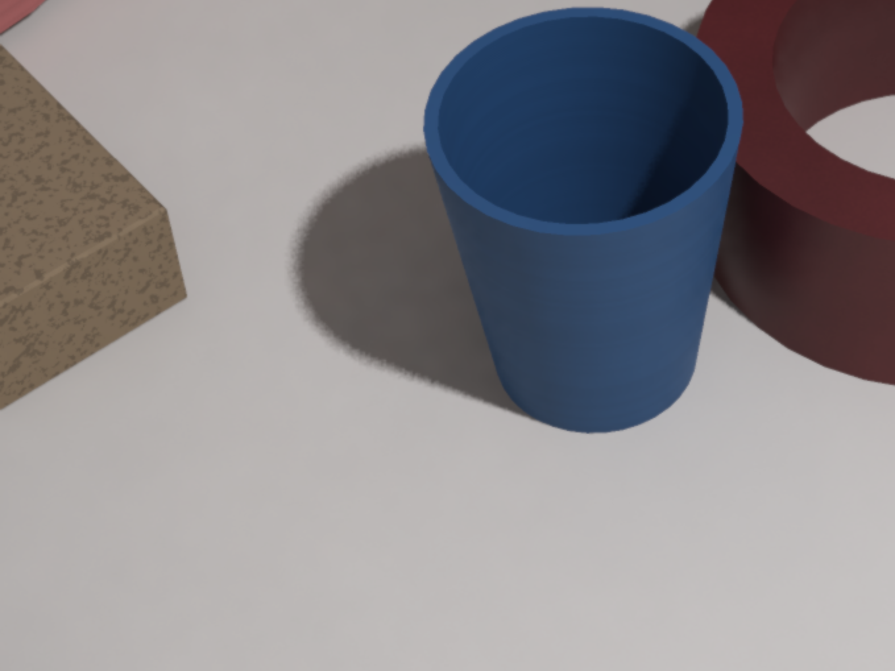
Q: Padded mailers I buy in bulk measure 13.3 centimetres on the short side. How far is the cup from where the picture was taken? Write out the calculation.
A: Actual span: about 6.0 cm
Endpoints: (440, 189), (719, 244)
Span in the image = sqrt((719 - 440)^2 + (244 - 189)^2) = 284 px
Focal length: about 2570 px
Depth = focal length * actual span / span in the image = 2570 * 6.0 / 284 = 54.3 cm
